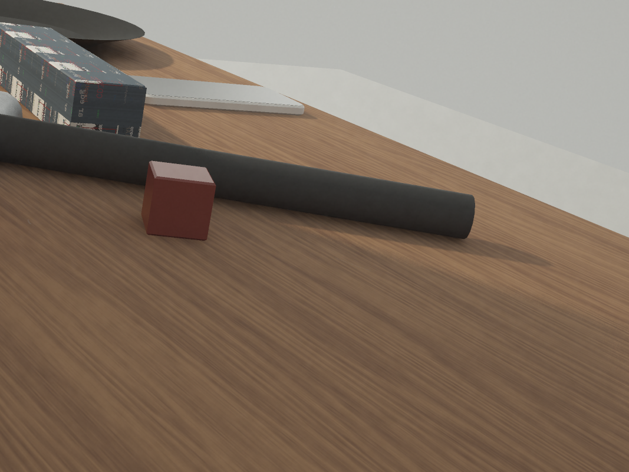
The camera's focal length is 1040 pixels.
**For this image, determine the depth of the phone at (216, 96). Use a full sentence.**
The distance from the camera to the phone at (216, 96) is 31.8 in.

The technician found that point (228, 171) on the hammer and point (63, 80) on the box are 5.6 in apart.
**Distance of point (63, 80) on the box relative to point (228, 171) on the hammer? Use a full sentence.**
As the crow flies, point (228, 171) on the hammer to point (63, 80) on the box is 5.6 in.

